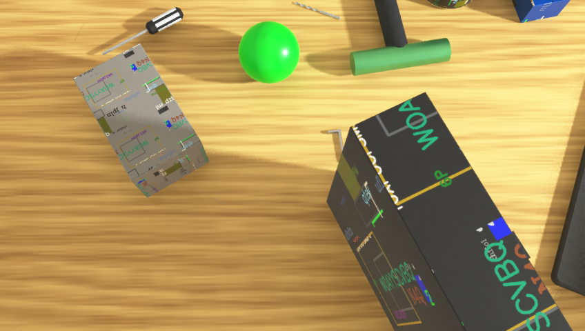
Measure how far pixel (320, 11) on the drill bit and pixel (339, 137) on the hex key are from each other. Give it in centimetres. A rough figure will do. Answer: 16 cm
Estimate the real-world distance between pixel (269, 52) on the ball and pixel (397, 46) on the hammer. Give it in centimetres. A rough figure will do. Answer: 15 cm
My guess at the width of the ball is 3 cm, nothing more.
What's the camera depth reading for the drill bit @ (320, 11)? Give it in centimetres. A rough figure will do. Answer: 66 cm
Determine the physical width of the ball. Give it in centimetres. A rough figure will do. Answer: 6 cm
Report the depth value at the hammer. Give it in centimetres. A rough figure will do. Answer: 62 cm
